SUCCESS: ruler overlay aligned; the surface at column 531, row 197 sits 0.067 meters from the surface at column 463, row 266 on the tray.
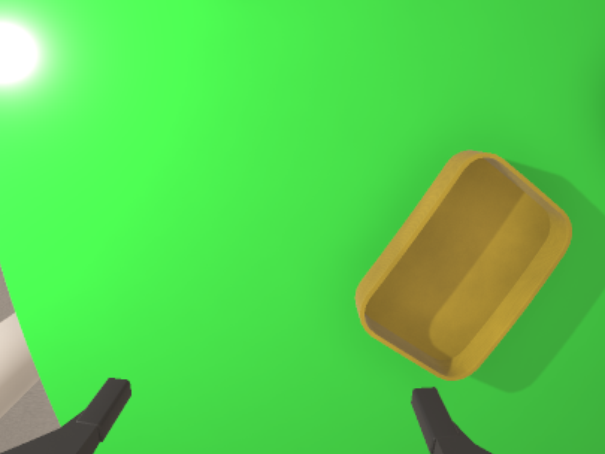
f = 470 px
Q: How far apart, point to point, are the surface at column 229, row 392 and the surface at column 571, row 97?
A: 0.326 meters
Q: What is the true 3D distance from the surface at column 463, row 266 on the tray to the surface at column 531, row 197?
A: 0.067 meters
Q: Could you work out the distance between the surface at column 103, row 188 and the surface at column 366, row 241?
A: 0.181 meters
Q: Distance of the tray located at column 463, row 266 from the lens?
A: 0.31 meters
